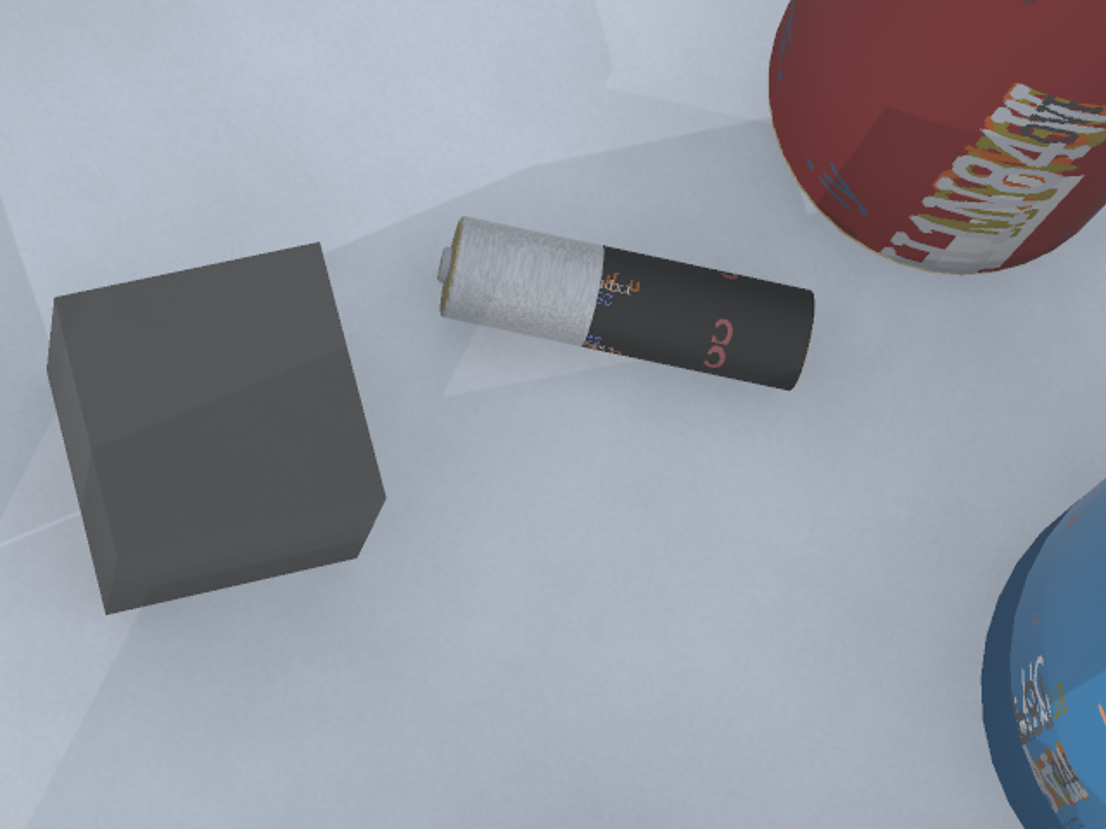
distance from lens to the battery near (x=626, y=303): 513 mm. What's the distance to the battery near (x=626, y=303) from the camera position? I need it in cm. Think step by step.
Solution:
Depth ≈ 51.3 cm, as given
There's nothing to calculate: the depth is 51.3 cm.
